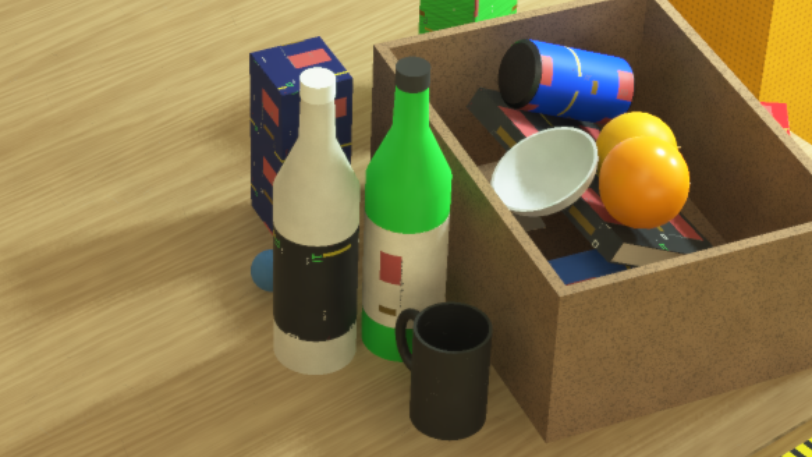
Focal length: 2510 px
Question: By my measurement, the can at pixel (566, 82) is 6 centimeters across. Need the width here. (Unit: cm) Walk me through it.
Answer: True size = 6.0 cm (from the question)
Answer: 6.0 cm
